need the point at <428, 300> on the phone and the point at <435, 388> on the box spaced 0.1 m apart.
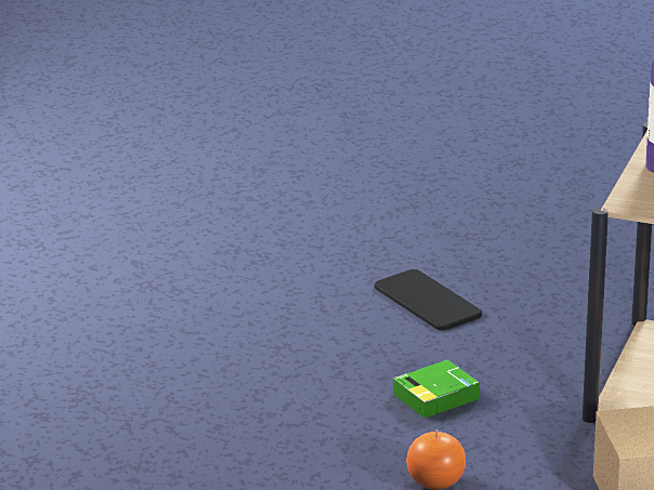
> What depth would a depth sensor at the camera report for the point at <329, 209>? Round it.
~3.7 m
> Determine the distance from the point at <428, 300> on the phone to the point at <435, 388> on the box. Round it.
~0.3 m
